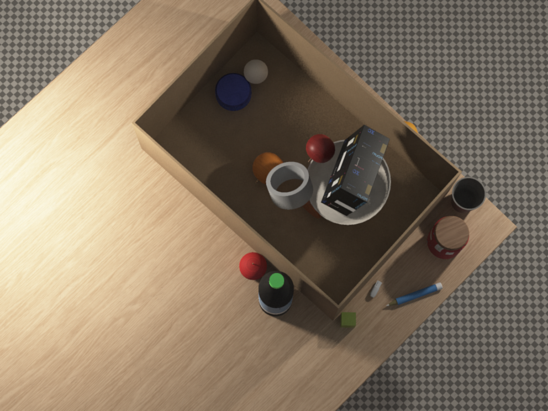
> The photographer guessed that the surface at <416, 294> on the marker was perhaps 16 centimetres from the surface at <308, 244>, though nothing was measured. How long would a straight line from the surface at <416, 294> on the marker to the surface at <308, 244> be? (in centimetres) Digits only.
27
